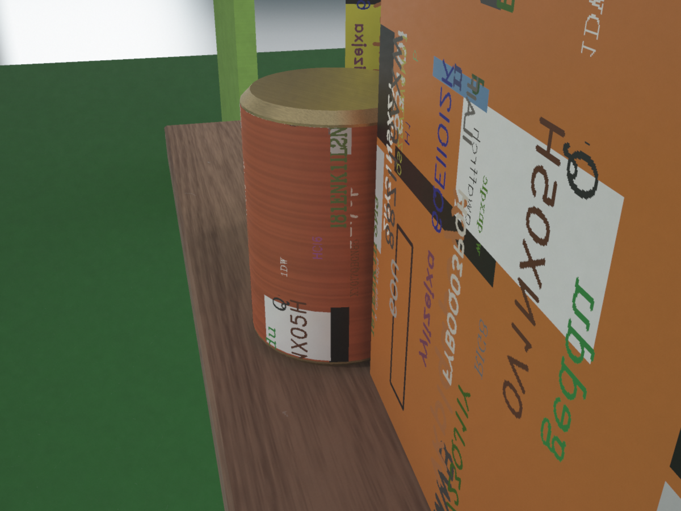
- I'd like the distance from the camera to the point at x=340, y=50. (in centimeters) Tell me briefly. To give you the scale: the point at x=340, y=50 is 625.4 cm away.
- The depth is 625.4 cm.
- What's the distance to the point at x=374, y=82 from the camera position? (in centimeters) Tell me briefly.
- The camera is 38.8 cm from the point at x=374, y=82.
